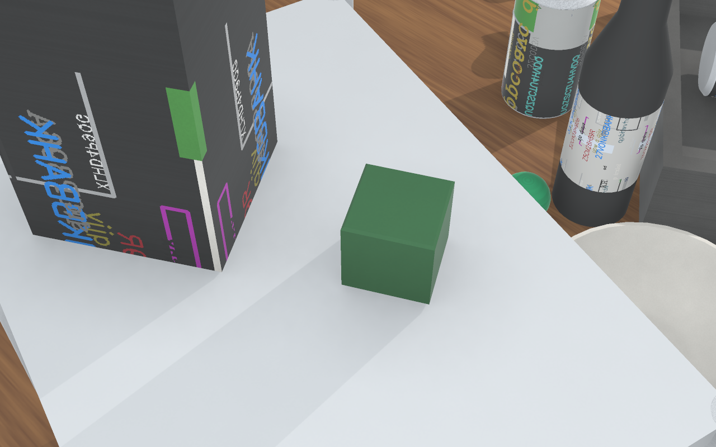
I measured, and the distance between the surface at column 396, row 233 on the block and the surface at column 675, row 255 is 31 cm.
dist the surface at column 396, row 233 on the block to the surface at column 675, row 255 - 31 cm
